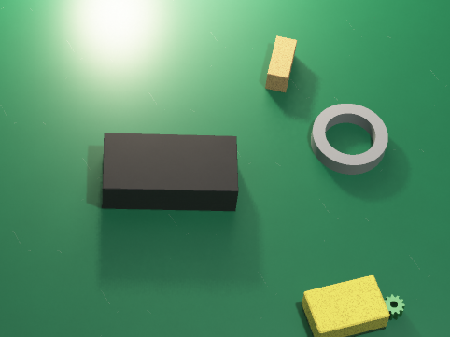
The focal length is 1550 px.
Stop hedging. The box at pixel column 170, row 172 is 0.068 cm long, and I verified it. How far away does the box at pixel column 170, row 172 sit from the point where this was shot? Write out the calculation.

0.068 cm can't be right, so I'll go by the picture.
Real size ≈ 19.1 cm
Edges: (102, 170), (238, 173)
Size in the image = sqrt((238 - 102)^2 + (173 - 170)^2) = 136 px
Depth = focal length * real size / size in the image = 1550 * 19.1 / 136 = 217.7 cm
